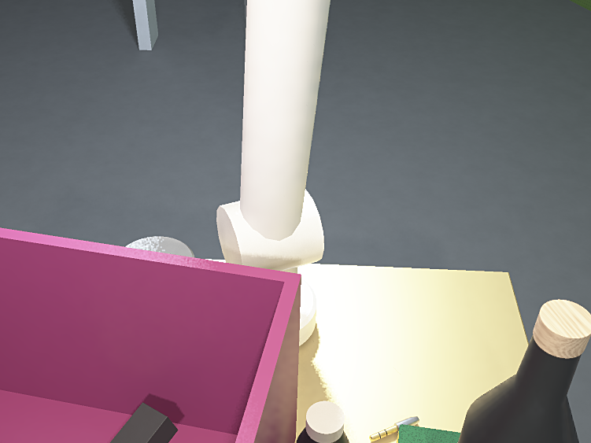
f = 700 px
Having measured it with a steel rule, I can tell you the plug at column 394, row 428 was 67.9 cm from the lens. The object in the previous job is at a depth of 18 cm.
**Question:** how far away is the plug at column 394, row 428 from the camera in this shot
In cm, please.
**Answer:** 67.9cm

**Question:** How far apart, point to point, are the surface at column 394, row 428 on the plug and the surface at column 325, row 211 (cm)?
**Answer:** ~139.8cm

